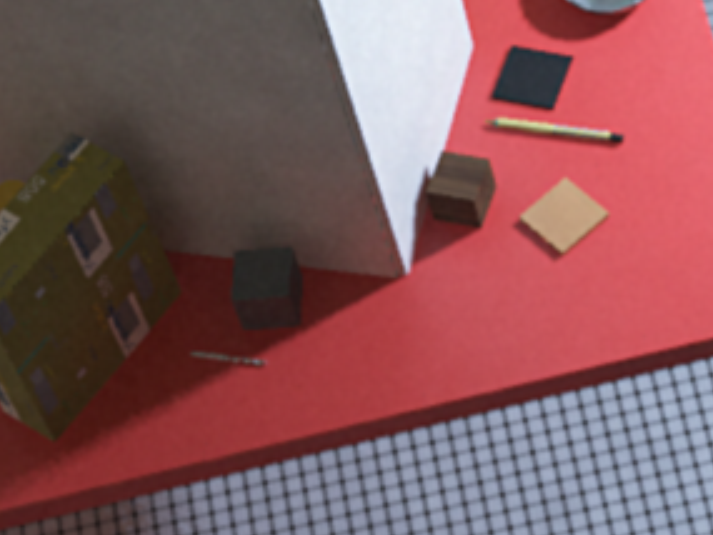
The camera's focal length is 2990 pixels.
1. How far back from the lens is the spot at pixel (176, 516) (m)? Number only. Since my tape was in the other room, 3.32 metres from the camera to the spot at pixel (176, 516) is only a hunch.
3.27
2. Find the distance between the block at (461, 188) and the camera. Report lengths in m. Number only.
2.48
